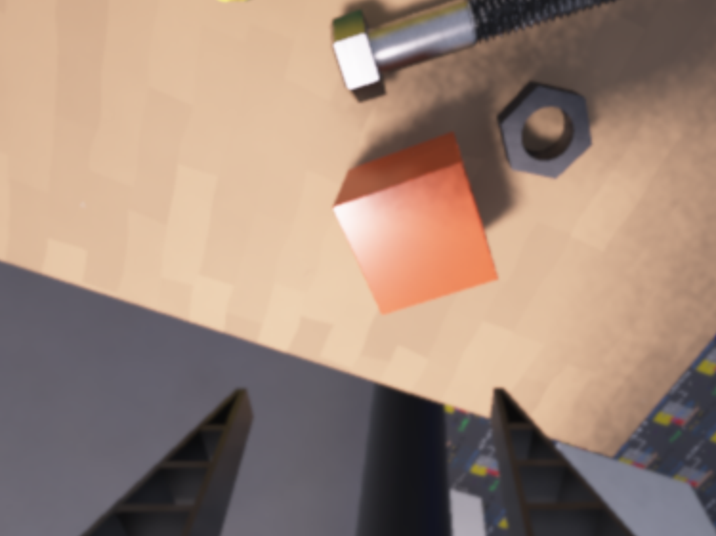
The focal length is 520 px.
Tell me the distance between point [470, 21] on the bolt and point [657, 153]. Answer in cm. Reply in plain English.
Roughly 12 cm.

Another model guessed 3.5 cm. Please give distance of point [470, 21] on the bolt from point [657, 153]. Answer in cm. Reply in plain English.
Close to 12 cm.

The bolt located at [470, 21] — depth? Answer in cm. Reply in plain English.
About 22 cm.

